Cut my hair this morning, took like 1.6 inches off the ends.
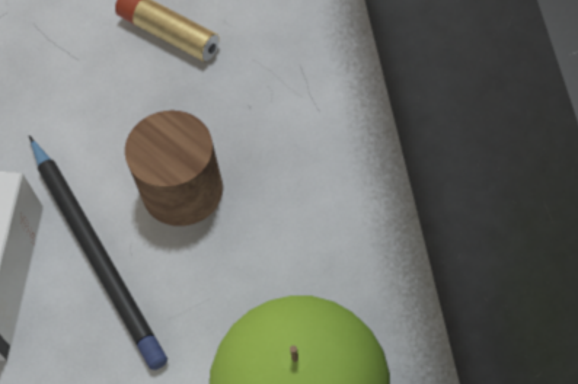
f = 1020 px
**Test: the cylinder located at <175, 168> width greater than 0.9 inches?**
yep

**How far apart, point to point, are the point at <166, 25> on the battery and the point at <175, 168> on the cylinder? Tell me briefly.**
About 3.6 inches, straight-line.

